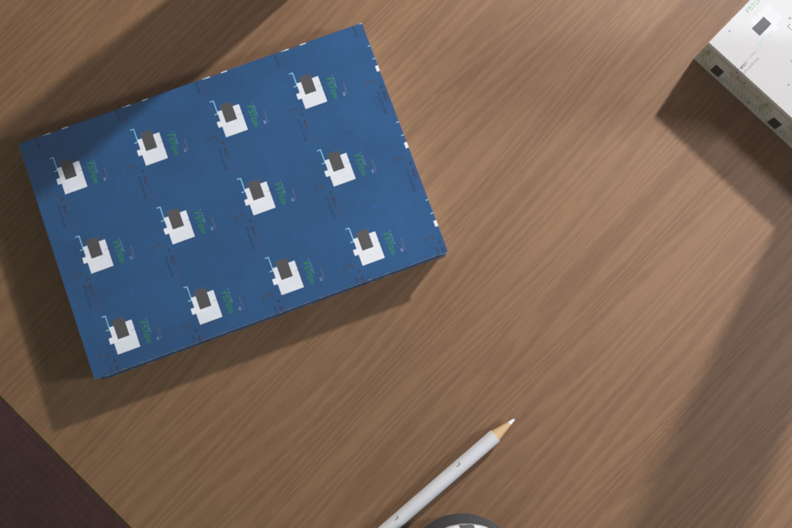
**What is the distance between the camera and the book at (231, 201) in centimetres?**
58.2 centimeters

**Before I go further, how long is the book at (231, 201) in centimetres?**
24.1 centimeters

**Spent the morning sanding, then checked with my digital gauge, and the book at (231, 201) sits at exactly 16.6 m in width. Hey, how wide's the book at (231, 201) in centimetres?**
About 16.6 centimeters, going by the photo. Is 16.6 m a typo?

